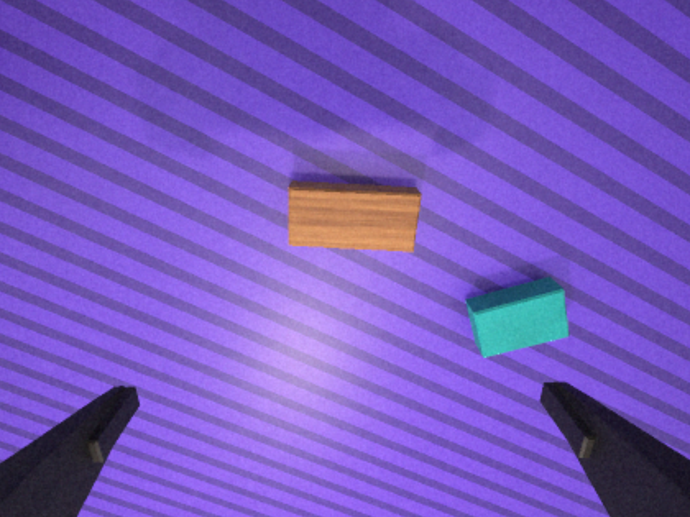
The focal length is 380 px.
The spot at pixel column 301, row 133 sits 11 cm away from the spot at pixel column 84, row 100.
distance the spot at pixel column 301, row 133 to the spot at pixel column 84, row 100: 11 cm
